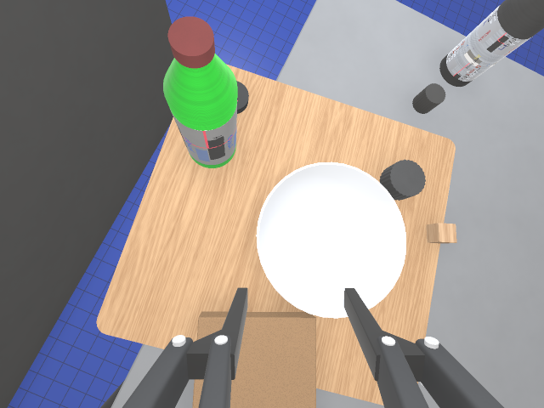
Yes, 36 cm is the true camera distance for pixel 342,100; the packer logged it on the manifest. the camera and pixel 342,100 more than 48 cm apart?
No.

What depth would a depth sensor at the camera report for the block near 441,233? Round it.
It's 32 cm away.

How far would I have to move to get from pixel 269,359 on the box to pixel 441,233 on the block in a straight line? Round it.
Straight line: 22 cm.

